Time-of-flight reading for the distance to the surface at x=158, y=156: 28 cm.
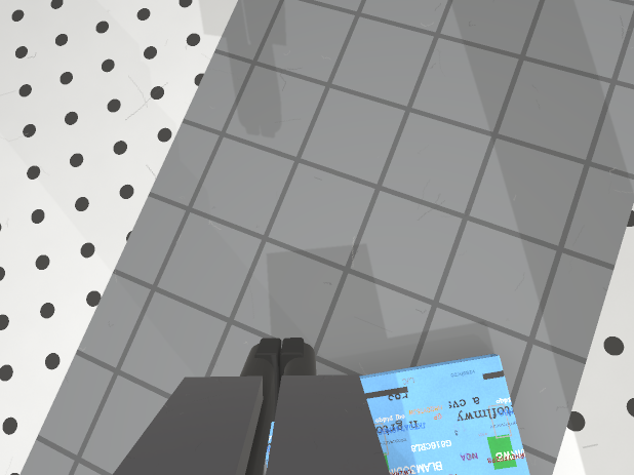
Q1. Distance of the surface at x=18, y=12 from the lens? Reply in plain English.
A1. Along the camera's viewing axis, the surface at x=18, y=12 is 31.6 cm out.

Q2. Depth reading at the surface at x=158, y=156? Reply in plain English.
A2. The depth of the surface at x=158, y=156 is 28 cm.

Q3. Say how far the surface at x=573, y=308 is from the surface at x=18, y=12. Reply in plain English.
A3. Between the surface at x=573, y=308 and the surface at x=18, y=12, the distance is 43.6 cm.

